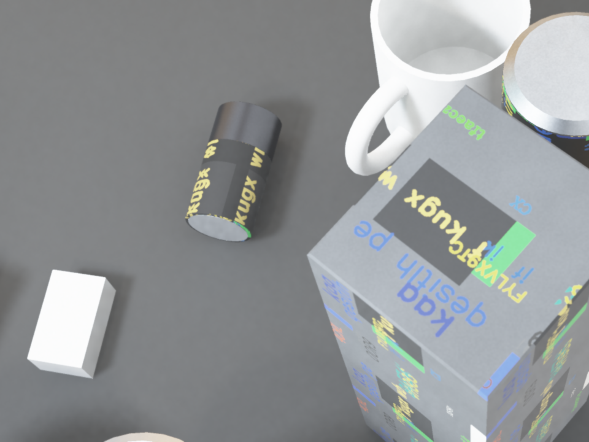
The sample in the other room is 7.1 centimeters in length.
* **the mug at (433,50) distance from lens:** 60.1 centimeters
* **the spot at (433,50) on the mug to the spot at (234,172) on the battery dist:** 12.6 centimeters
